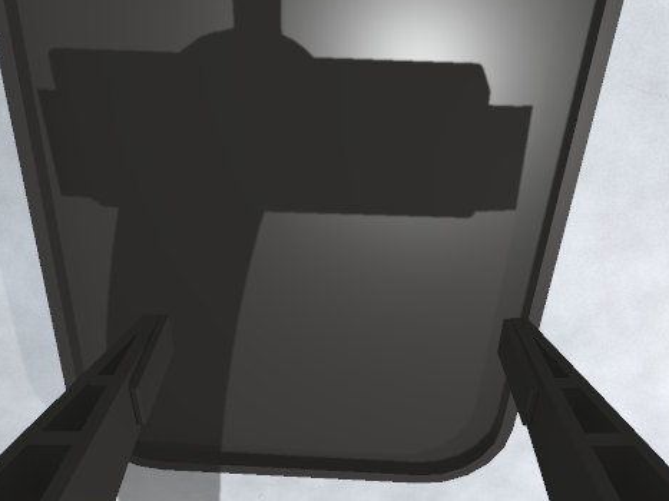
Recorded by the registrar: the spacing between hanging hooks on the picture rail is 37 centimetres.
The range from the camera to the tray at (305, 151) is 22 centimetres.
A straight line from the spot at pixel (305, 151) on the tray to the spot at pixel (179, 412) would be 15 centimetres long.
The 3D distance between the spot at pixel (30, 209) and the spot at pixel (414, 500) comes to 23 centimetres.
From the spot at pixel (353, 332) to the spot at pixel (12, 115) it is 16 centimetres.
